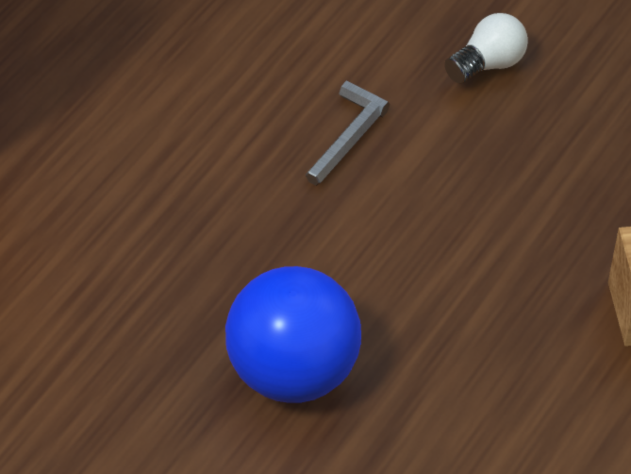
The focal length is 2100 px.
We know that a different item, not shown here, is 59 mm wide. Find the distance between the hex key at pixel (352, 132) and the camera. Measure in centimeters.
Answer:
Maybe 97.5 cm.
